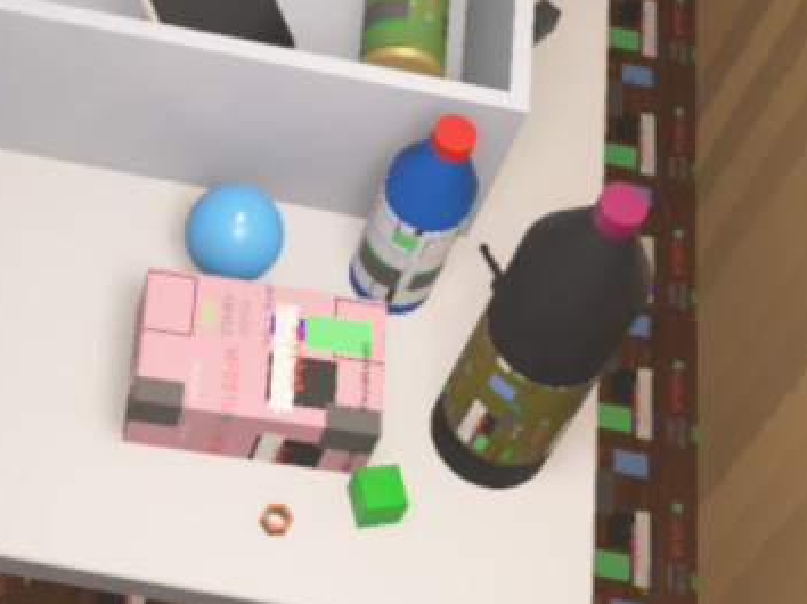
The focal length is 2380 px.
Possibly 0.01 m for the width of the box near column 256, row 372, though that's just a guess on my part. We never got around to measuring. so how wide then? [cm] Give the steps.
Distance from the camera ≈ 162.7 cm
Edges: (246, 459), (271, 285)
Size in pixels = √((271 - 246)² + (459 - 285)²) = 176 px
True size = distance from the camera × size in pixels / focal length = 162.7 × 176 / 2380 = 12.0 cm
